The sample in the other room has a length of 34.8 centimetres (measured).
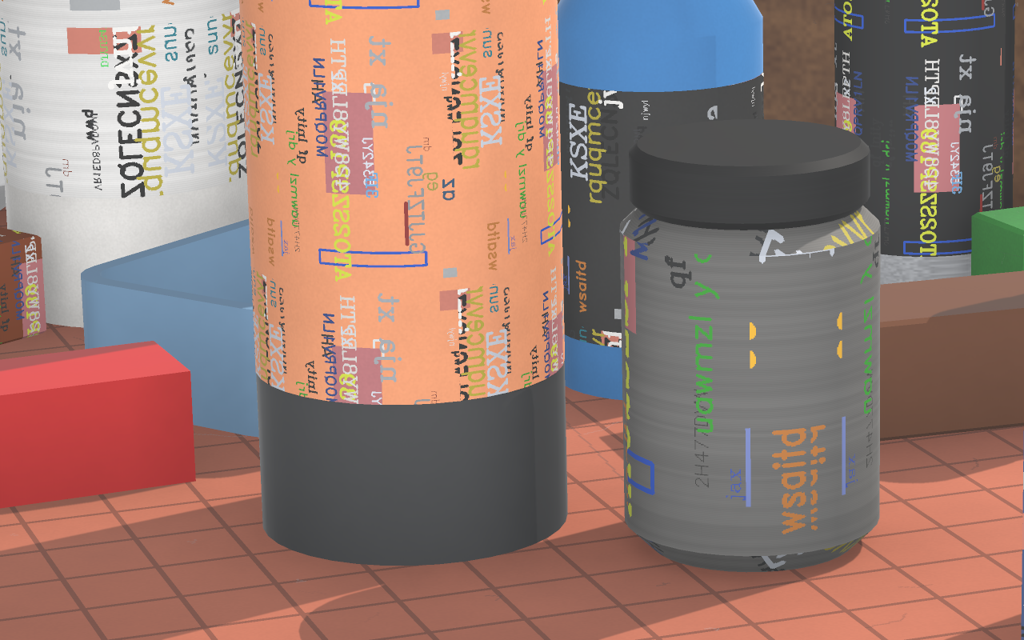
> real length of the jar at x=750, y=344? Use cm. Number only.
10.9
